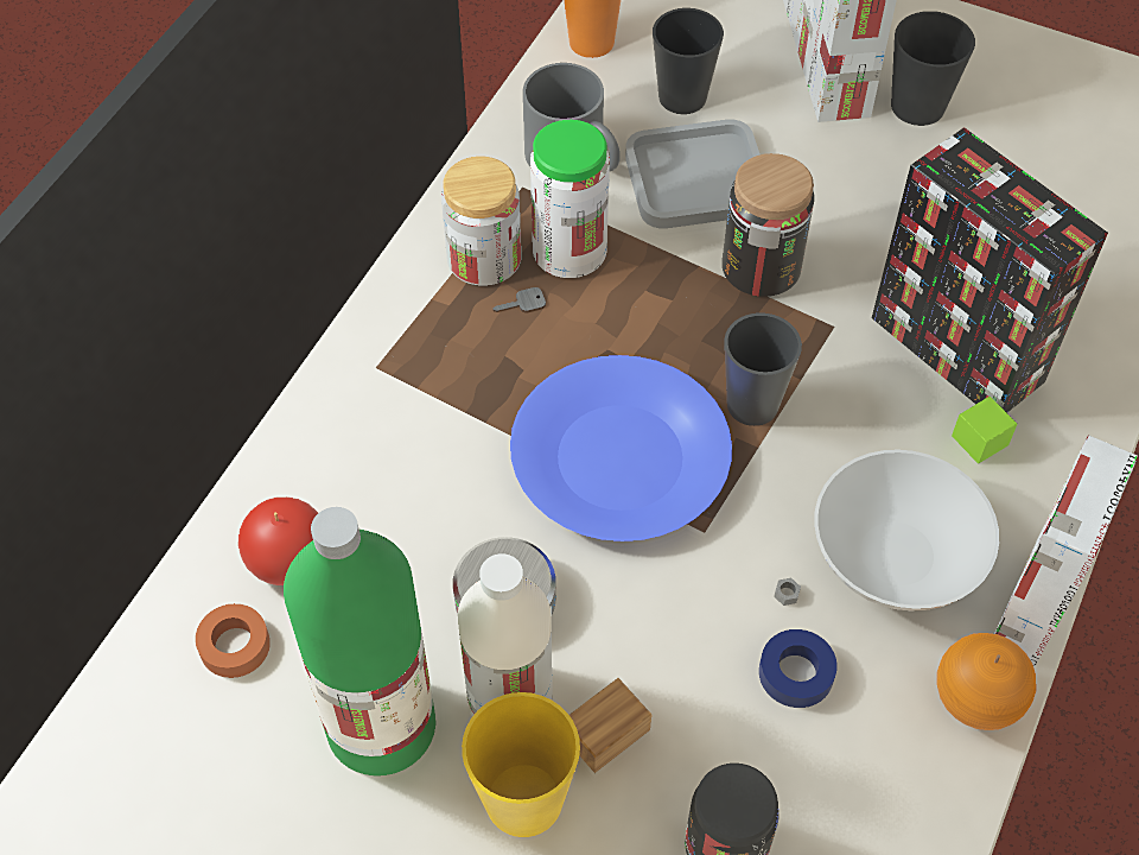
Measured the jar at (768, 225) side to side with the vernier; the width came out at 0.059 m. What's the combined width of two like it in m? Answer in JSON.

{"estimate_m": 0.118}

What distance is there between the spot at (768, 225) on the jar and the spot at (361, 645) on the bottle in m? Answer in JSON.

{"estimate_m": 0.474}

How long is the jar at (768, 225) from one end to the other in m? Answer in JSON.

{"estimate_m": 0.109}

